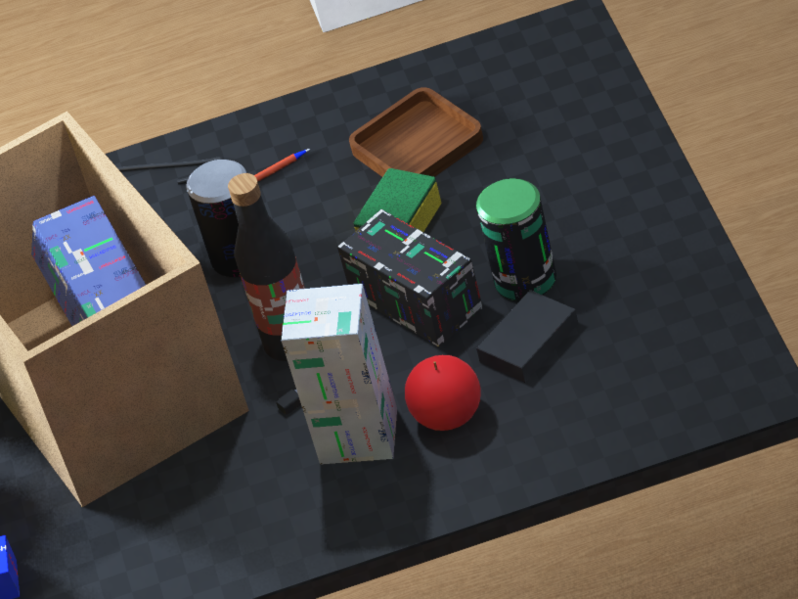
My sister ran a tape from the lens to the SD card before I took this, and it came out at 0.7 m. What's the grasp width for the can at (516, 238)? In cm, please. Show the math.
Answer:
Depth ~ 300.7 cm
Opposite edges: (485, 245), (547, 232)
Size in pixels = sqrt((547 - 485)**2 + (245 - 232)**2) = 63 px
Focal length ~ 2920 px
True size = depth * size in pixels / focal length = 300.7 * 63 / 2920 = 6.5 cm
